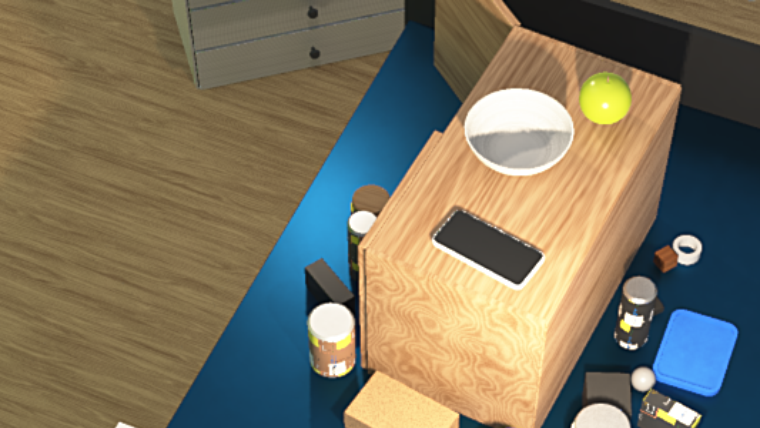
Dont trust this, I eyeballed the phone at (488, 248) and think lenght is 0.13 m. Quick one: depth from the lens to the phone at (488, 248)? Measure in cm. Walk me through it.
True size ≈ 15.5 cm
Opposite edges: (443, 226), (534, 273)
Size in pixels = √((534 - 443)² + (273 - 226)²) = 102 px
Focal length ≈ 1750 px
Distance from the camera = focal length · true size / size in pixels = 1750 · 15.5 / 102 = 265.9 cm
